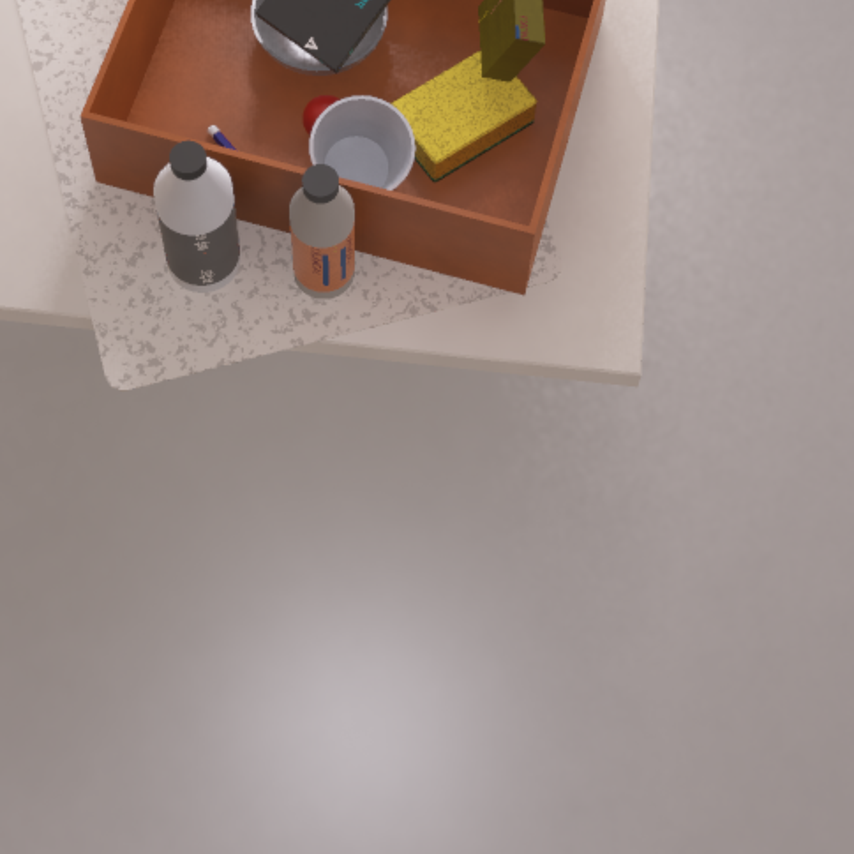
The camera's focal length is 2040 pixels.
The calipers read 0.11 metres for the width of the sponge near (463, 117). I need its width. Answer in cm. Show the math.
Physical size = 11.0 cm (from the question)
Answer: 11.0 cm
